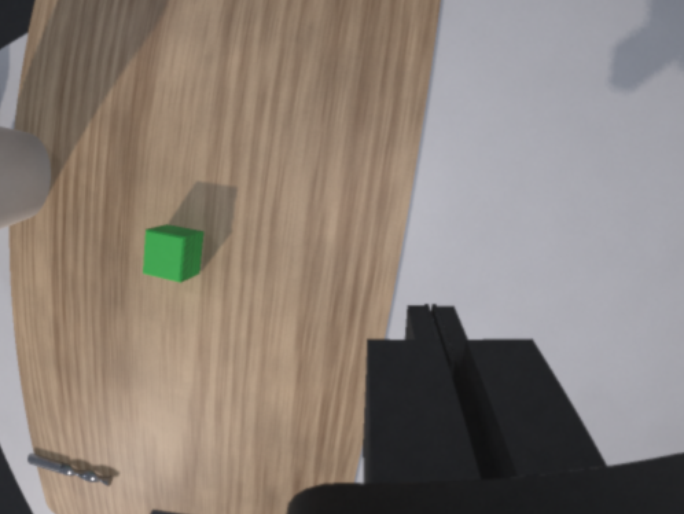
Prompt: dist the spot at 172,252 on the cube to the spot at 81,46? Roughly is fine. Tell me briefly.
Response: Roughly 0.14 meters.

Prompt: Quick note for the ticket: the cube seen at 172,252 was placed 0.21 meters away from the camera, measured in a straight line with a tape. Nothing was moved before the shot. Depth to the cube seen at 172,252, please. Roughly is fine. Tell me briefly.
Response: That's given as 0.21 meters.

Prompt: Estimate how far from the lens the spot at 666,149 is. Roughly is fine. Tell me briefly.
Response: Depth: 0.19 meters.

